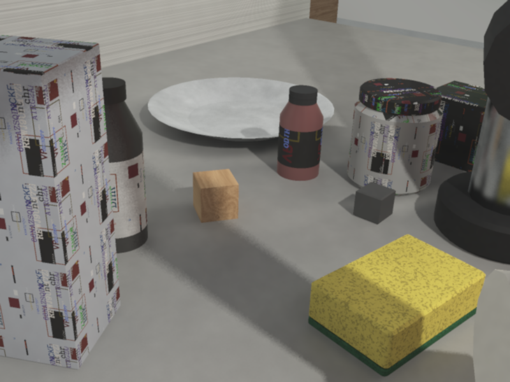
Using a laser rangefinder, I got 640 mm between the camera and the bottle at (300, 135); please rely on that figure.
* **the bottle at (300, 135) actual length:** 102 mm
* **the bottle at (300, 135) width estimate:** 46 mm
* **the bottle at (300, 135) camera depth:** 640 mm
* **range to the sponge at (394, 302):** 414 mm
